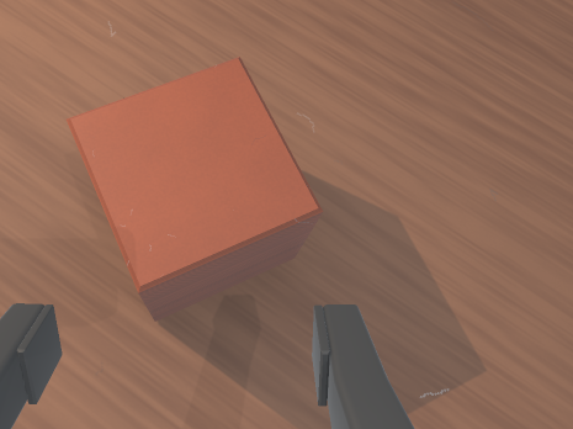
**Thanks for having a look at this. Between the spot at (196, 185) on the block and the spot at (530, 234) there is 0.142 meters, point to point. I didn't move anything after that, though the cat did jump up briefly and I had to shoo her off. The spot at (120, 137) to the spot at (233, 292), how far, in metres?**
about 0.074 meters

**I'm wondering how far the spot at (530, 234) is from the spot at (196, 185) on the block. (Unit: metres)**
0.142 meters

